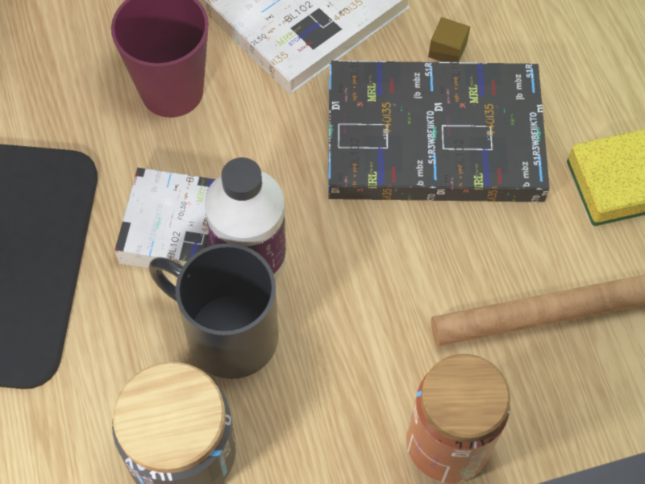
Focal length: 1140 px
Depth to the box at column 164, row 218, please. 955 millimeters
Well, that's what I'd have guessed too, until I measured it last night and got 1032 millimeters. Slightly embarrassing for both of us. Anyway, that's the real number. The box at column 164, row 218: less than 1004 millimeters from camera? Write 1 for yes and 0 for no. 0
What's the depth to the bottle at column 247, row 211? 926 millimeters
